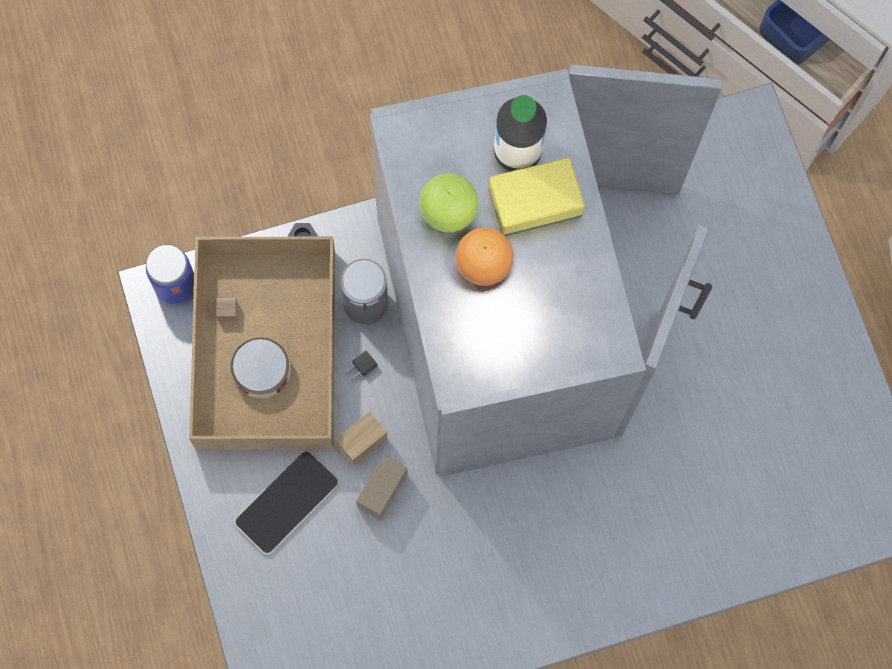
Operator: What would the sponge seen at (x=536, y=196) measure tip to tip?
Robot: 0.4 feet
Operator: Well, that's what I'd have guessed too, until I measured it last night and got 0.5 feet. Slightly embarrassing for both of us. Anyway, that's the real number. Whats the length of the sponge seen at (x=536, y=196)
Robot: 0.5 feet
